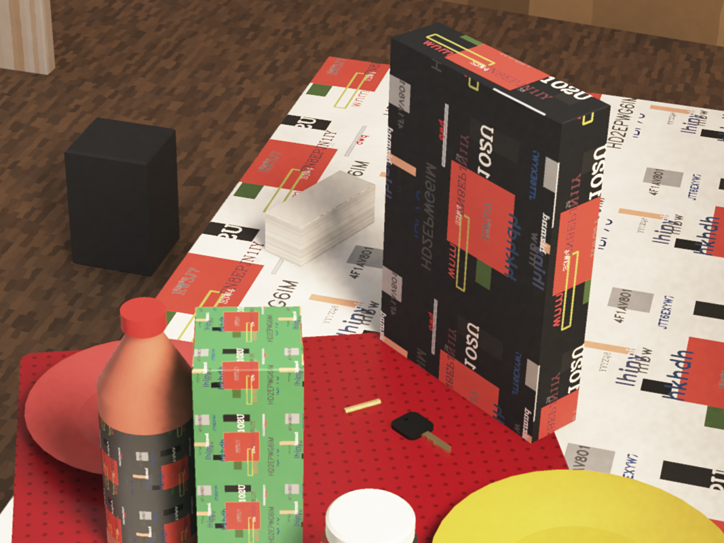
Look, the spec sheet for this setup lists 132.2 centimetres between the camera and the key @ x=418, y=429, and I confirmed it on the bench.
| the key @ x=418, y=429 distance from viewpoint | 132.2 centimetres. |
